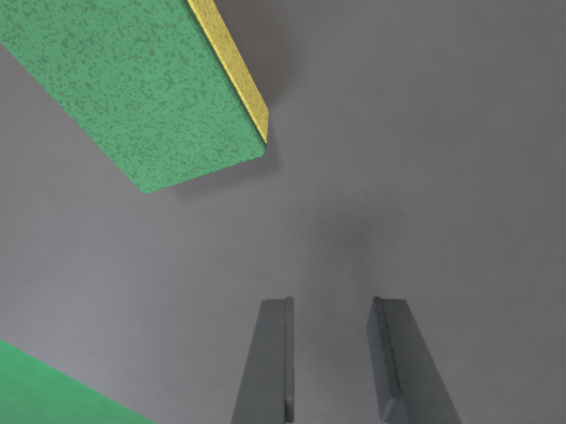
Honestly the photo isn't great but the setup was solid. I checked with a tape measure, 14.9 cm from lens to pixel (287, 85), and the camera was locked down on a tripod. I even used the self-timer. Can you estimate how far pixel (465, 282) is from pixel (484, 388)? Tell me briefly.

As the crow flies, pixel (484, 388) to pixel (465, 282) is 21.5 cm.

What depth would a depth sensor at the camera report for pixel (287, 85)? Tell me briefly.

Measured from the camera, pixel (287, 85) is 14.9 cm away.

